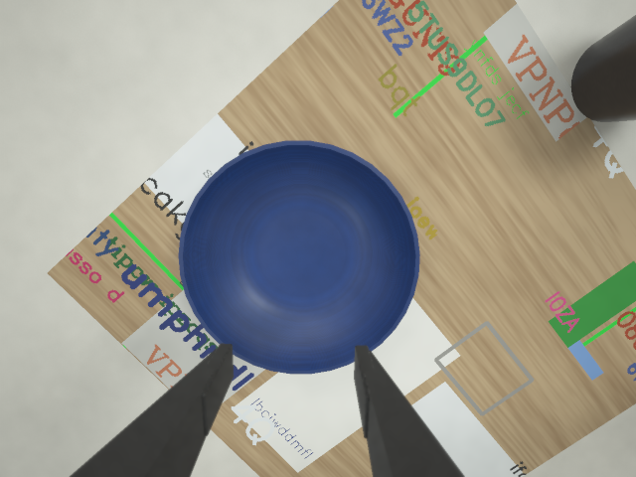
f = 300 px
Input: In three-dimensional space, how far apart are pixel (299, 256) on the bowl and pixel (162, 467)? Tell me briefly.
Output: That's roughly 177 mm.
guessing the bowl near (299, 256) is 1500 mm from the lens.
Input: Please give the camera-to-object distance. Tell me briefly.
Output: It's roughly 242 mm from the lens.
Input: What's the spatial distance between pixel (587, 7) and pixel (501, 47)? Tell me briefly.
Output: That's roughly 66 mm.
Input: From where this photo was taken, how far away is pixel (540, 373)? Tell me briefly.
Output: Around 266 mm.
